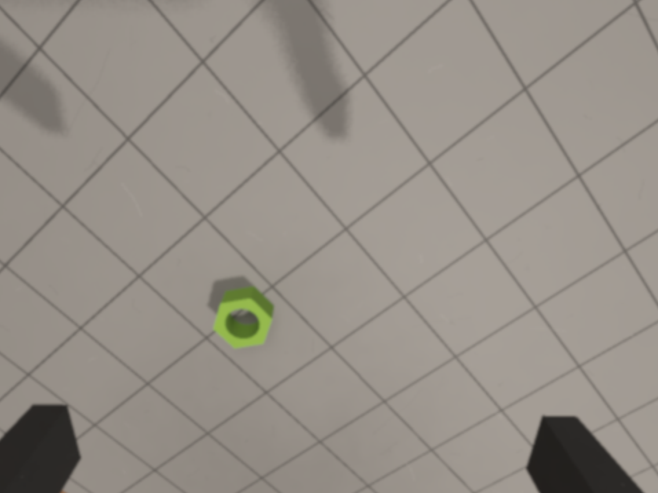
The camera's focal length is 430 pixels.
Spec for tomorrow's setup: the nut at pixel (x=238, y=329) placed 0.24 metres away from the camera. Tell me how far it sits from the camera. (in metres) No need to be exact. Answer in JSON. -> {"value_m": 0.22}
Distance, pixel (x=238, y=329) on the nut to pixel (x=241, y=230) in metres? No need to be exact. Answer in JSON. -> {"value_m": 0.05}
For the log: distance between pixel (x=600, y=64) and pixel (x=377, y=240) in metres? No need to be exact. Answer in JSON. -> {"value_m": 0.11}
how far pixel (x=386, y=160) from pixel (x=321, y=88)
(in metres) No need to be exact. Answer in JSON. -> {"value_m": 0.04}
